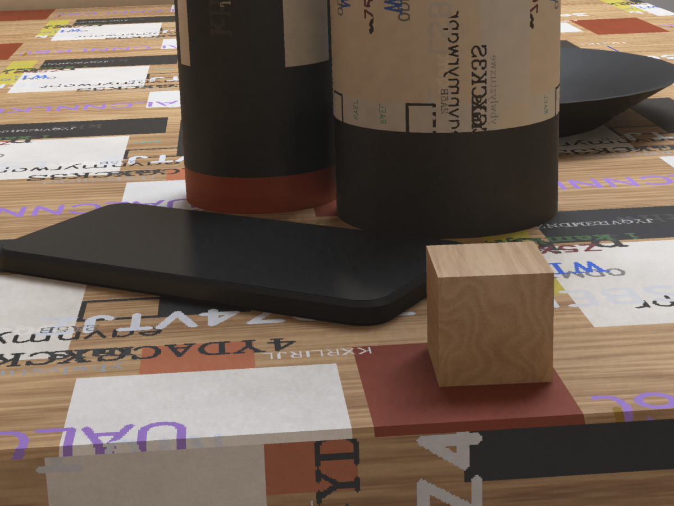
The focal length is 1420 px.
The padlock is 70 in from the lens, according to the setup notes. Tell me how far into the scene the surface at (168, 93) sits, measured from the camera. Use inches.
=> 33.6 in.
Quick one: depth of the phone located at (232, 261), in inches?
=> 18.8 in.
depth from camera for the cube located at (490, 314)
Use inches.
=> 15 in.
